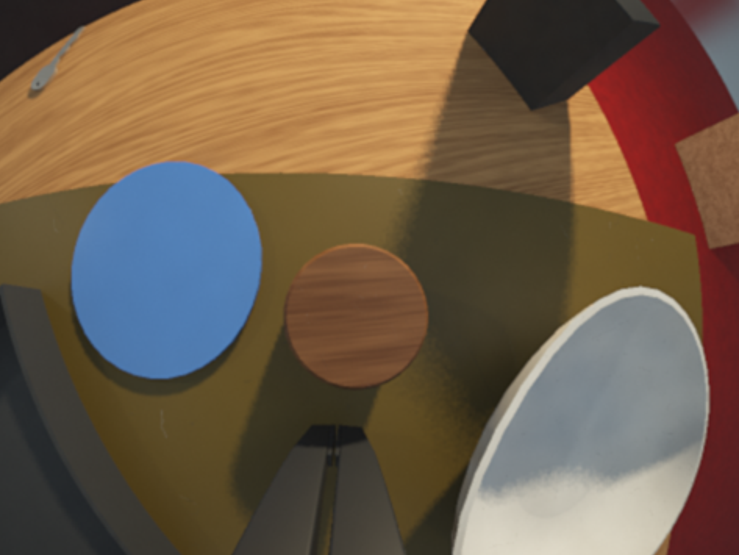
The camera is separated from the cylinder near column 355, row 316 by 9.6 centimeters.
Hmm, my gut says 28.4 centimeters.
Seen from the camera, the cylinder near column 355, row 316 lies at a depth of 9.6 centimeters.
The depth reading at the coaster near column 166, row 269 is 11.4 centimeters.
